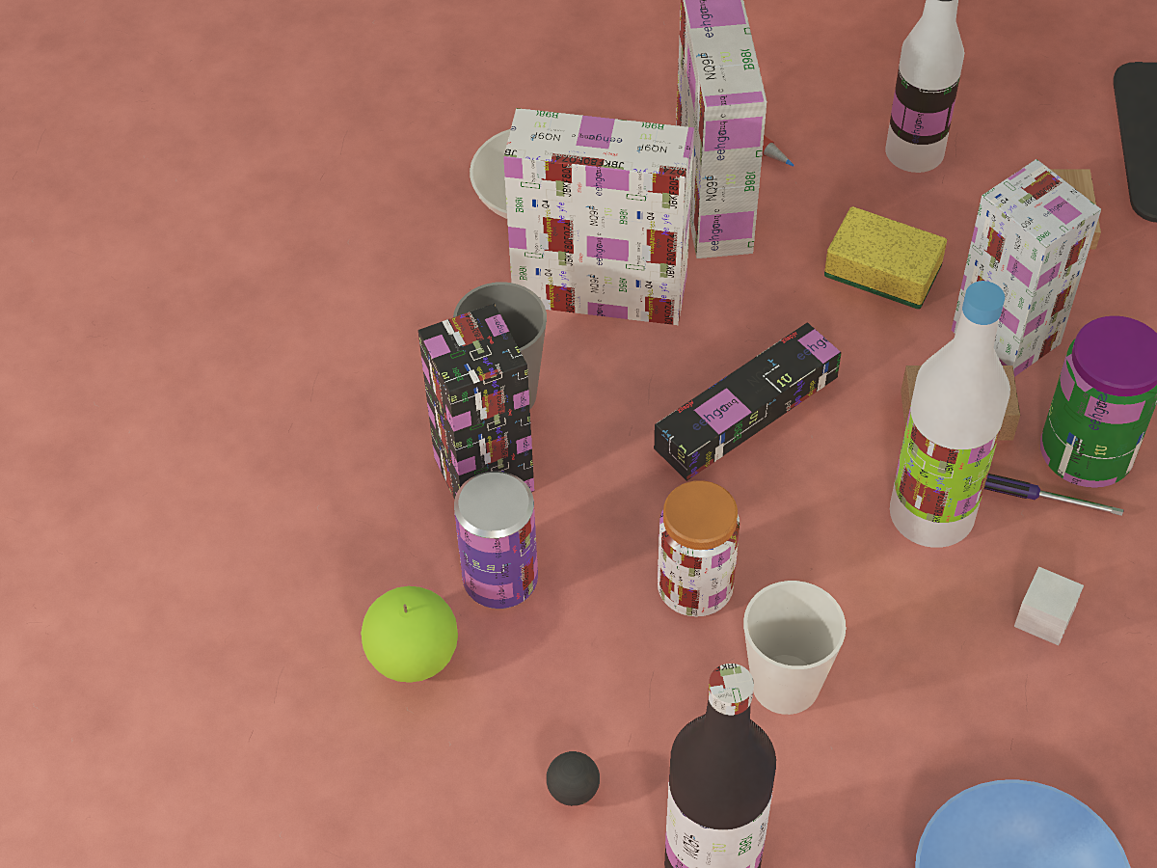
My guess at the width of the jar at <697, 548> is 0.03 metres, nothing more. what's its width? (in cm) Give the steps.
Distance from the camera ≈ 161.3 cm
Edge pixels: (658, 546), (736, 550)
Size in pixels = √((736 - 658)² + (550 - 546)²) = 78 px
Focal length ≈ 1960 px
Physical size = distance from the camera × size in pixels / focal length = 161.3 × 78 / 1960 = 6.4 cm
